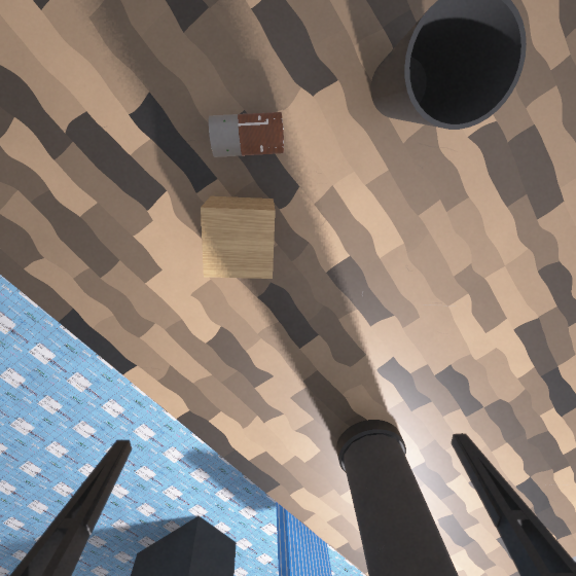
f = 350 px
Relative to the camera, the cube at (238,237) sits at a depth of 30 cm.
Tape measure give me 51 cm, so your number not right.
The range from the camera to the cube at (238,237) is 51 cm.
